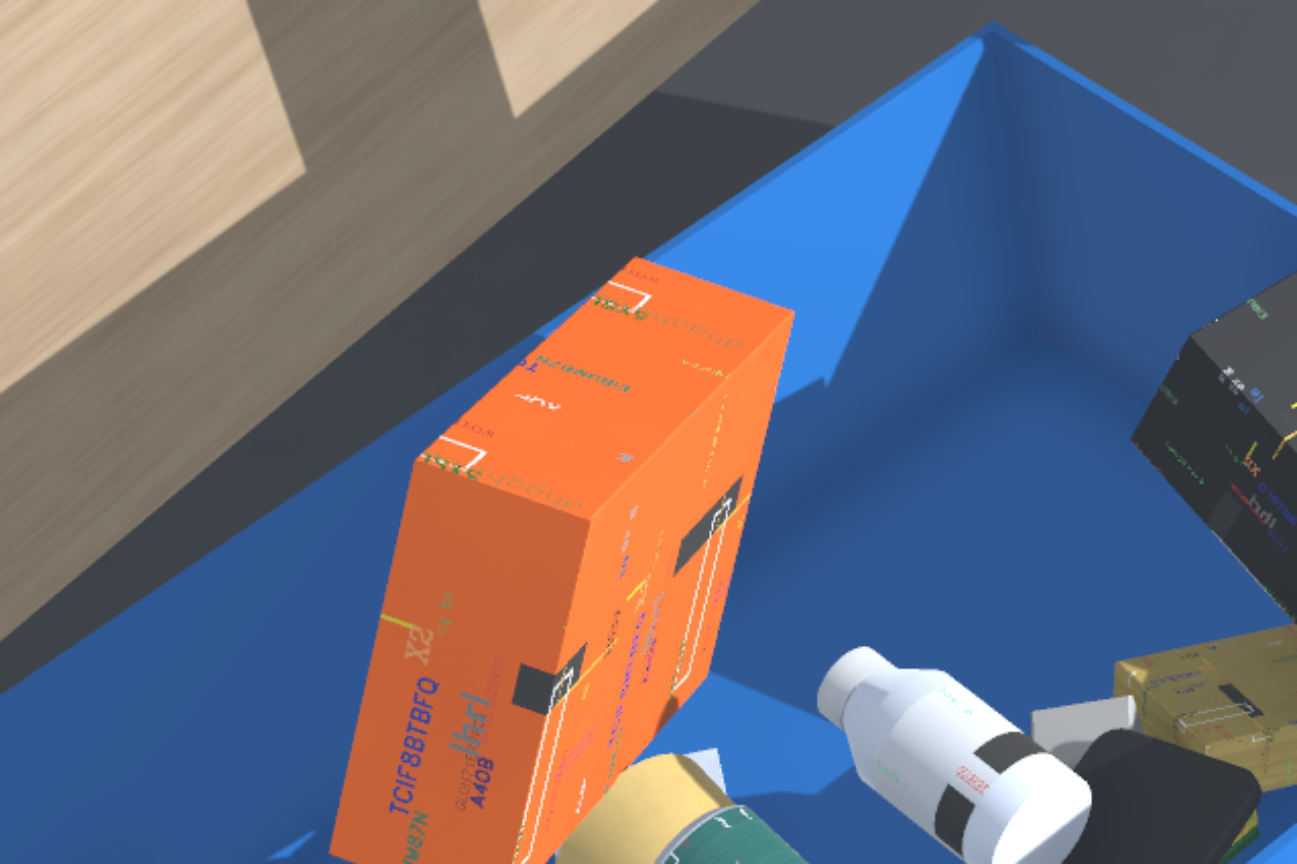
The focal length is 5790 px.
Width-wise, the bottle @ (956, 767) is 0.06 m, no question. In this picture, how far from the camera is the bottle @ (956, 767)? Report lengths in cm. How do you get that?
Physical size ≈ 6.0 cm (your figure)
Opposite edges: (907, 814), (991, 707)
Apparent size = sqrt((991 - 907)^2 + (814 - 707)^2) = 136 px
Distance = focal length * physical size / apparent size = 5790 * 6.0 / 136 = 255.4 cm
